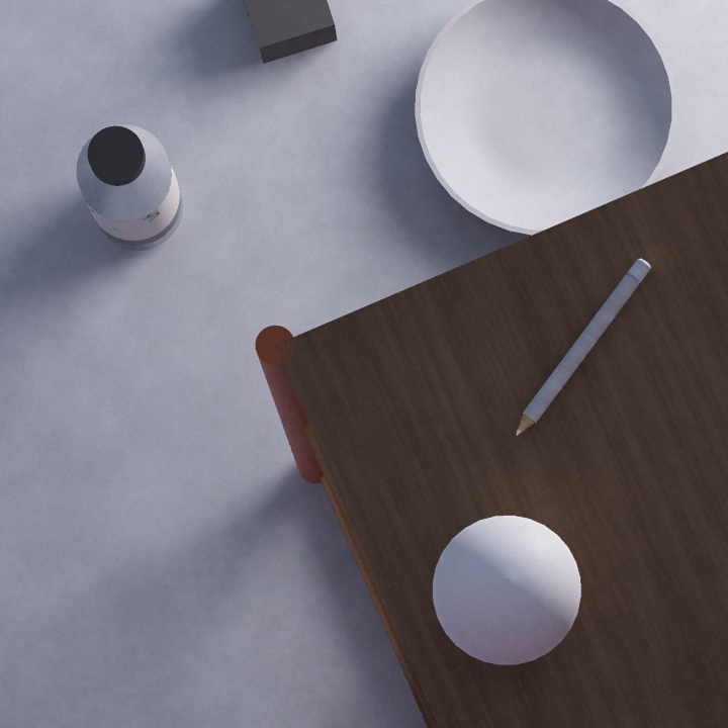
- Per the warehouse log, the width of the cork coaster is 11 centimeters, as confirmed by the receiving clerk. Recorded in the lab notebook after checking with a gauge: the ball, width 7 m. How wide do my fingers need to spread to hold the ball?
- Roughly 7 centimeters. The 7 m figure must have the wrong number or unit.
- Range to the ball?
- Roughly 180 centimeters
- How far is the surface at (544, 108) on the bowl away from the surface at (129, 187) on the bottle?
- Roughly 26 centimeters
